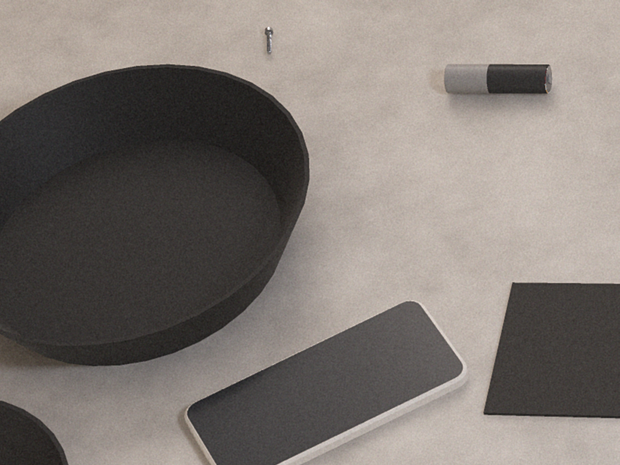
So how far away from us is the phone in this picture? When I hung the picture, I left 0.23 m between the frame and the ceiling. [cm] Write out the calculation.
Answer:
Physical size ≈ 15.7 cm
Edge pixels: (204, 454), (446, 336)
Size in the image = sqrt((446 - 204)^2 + (454 - 336)^2) = 269 px
Focal length ≈ 3120 px
Distance from the camera = focal length * physical size / size in the image = 3120 * 15.7 / 269 = 182.1 cm
